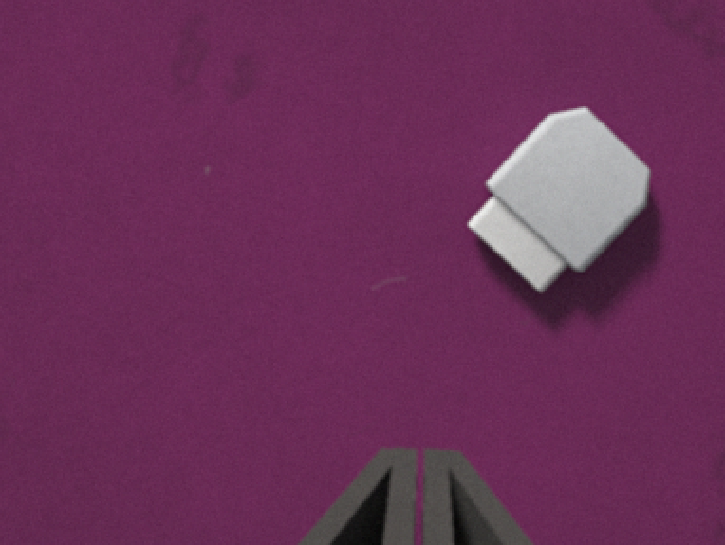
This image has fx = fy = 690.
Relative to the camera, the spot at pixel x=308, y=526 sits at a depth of 169 mm.
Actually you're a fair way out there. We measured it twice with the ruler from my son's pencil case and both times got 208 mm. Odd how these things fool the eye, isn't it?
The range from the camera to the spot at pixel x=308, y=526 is 208 mm.
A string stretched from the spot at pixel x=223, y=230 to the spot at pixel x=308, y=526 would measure 91 mm.
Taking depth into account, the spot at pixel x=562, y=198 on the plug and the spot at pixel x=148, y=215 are 115 mm apart.
